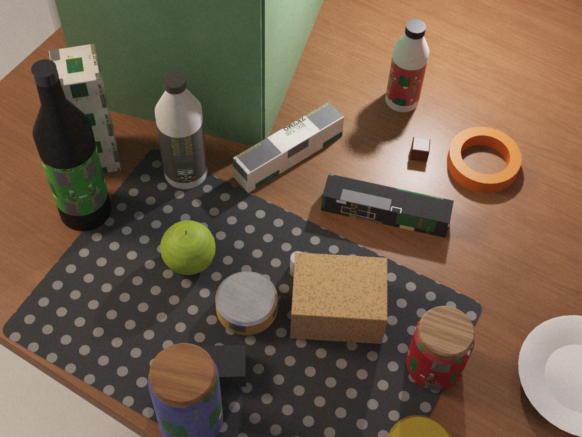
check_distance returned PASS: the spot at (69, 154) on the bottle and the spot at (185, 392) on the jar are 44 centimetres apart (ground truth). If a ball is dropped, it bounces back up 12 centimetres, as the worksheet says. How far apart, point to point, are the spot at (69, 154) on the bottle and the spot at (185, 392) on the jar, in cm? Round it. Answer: 44 centimetres
